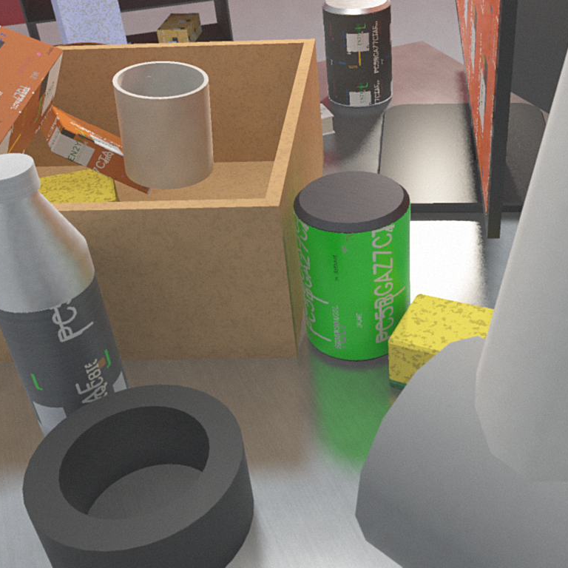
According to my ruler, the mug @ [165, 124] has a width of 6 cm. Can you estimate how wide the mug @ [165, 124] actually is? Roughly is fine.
6 cm.

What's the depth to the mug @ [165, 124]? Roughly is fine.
About 51 cm.

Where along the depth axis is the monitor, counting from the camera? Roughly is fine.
About 68 cm.

